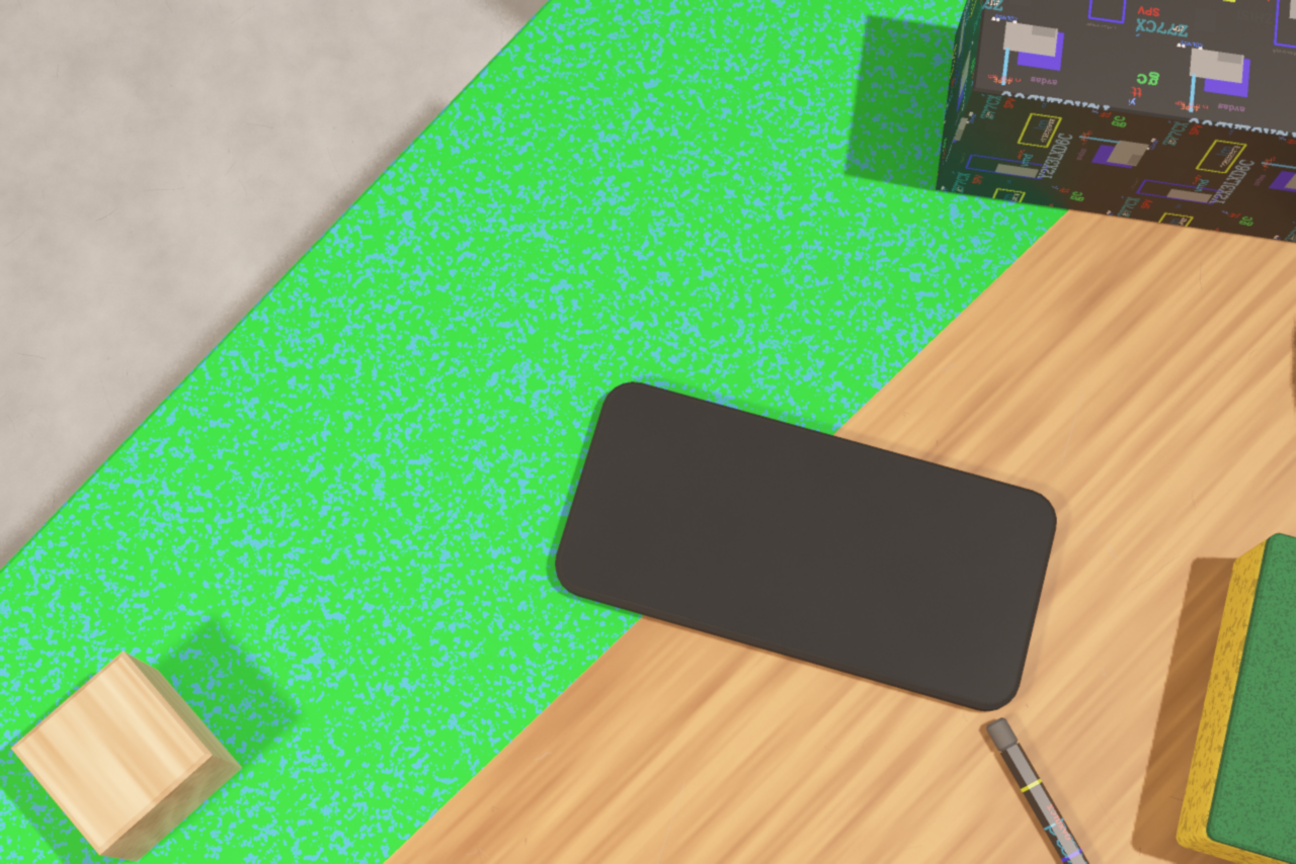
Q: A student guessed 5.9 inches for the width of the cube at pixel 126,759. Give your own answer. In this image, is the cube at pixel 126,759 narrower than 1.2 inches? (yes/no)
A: No.
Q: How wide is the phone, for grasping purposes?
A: Maybe 2.9 inches.
